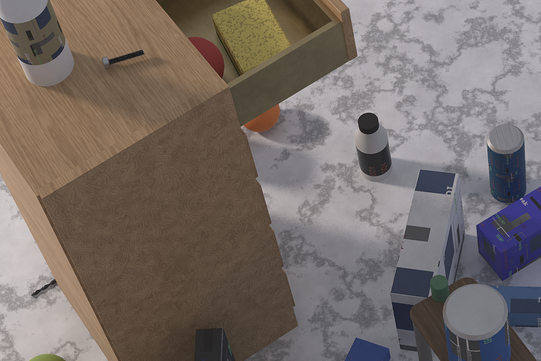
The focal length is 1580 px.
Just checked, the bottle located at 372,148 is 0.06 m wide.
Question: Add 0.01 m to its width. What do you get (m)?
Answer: 0.07 m.

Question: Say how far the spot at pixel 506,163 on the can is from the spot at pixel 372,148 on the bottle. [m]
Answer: About 0.26 m.

